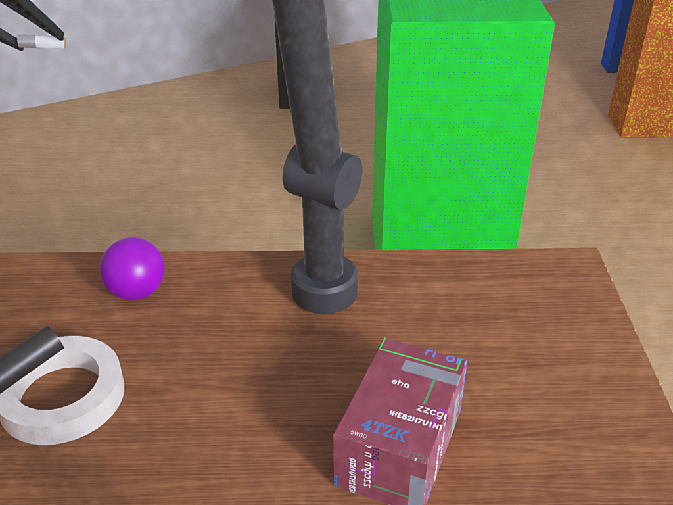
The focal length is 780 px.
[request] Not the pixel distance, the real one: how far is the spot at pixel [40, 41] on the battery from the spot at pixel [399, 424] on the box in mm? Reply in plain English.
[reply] Around 587mm.
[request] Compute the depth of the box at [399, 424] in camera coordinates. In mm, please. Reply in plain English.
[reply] 621mm, roughly.
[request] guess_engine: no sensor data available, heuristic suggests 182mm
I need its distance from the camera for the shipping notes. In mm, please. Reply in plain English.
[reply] Close to 621mm.
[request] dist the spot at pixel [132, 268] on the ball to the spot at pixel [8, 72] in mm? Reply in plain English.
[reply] About 2370mm, straight-line.
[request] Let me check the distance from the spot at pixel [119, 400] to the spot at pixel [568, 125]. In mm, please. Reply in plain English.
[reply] The distance is about 2418mm.
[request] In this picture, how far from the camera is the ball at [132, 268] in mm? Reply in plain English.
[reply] Around 803mm.
